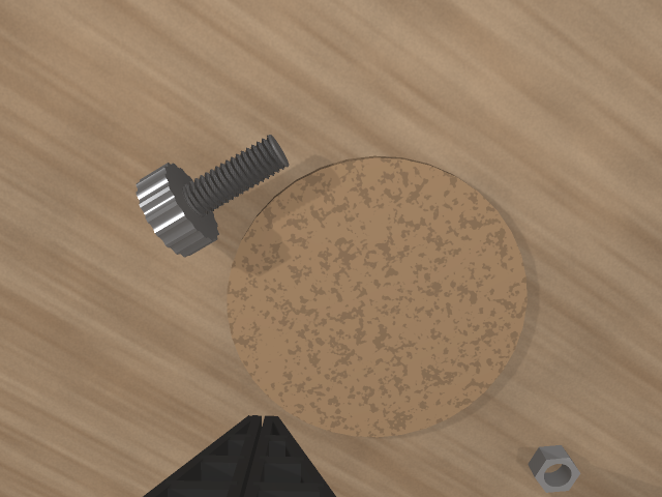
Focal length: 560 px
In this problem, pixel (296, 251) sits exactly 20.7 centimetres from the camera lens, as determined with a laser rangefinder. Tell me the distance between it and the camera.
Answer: That's 20.7 centimetres.
